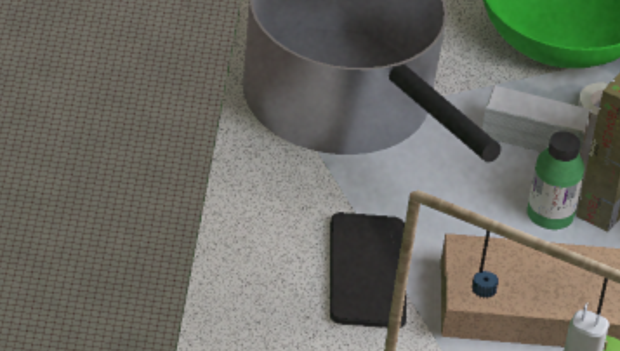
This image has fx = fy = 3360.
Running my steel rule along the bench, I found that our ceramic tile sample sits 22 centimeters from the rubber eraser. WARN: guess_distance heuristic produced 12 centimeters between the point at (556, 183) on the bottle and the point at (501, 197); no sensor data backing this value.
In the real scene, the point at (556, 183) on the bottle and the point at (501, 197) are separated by 9 centimeters, point to point.
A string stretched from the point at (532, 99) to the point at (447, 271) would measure 27 centimeters.
